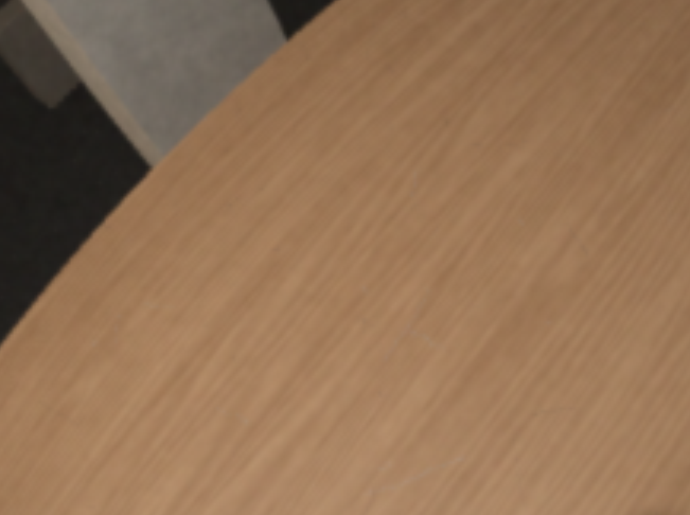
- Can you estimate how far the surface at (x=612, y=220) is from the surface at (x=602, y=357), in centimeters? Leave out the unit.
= 6.7
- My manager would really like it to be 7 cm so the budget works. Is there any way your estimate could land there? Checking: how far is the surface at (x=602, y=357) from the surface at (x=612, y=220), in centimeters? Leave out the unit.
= 6.7
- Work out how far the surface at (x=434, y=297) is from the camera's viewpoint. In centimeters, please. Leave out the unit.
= 28.7
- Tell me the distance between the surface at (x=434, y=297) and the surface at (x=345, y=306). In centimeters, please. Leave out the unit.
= 4.1
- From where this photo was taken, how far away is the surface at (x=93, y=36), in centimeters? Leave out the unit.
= 124.5
